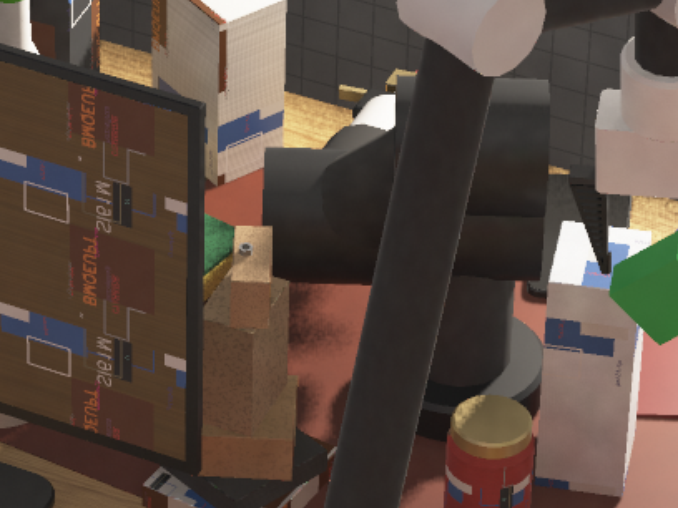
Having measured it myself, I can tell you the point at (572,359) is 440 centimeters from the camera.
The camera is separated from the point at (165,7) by 482 centimeters.
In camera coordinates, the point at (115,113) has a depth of 401 centimeters.
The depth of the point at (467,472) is 436 centimeters.
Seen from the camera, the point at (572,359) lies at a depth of 440 centimeters.
